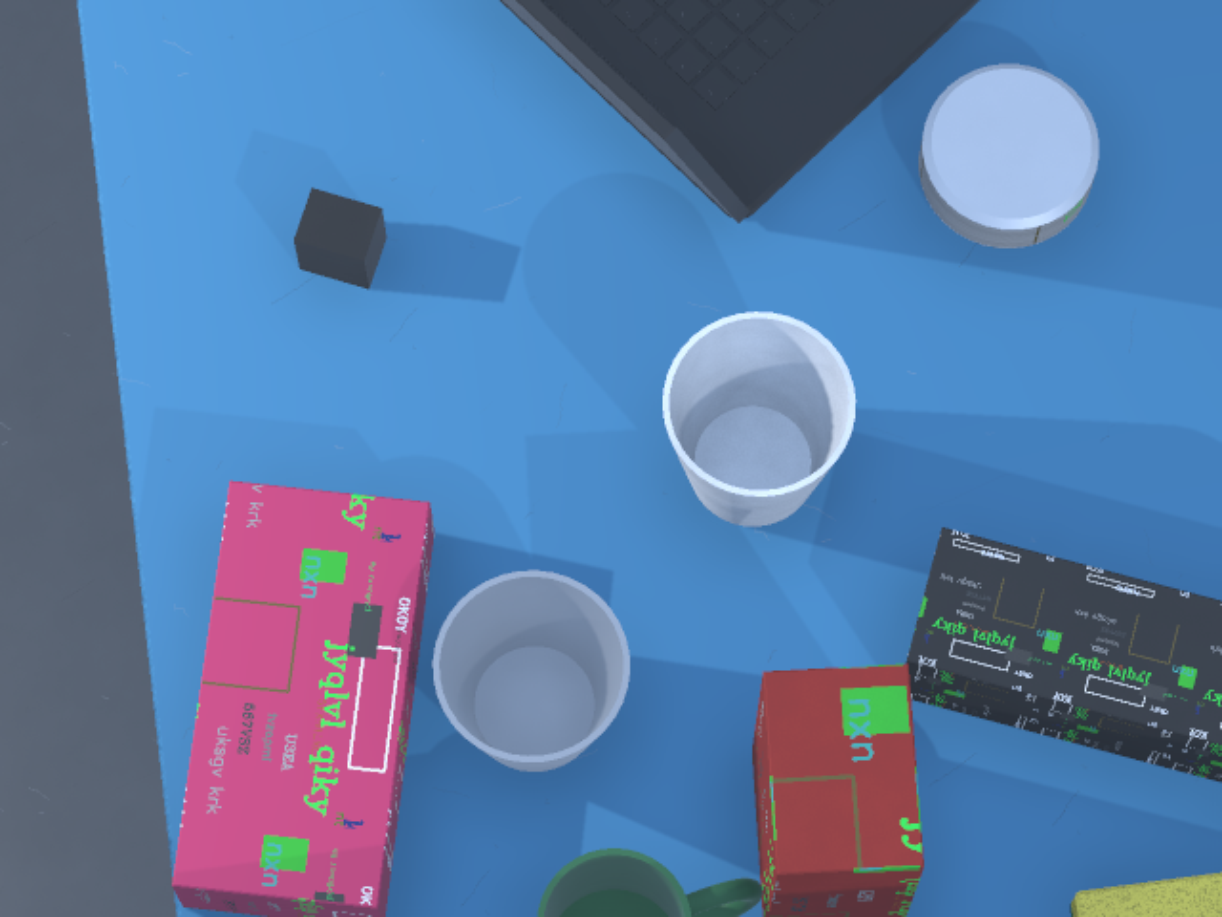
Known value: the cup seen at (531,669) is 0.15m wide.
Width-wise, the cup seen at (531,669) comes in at 0.15m.
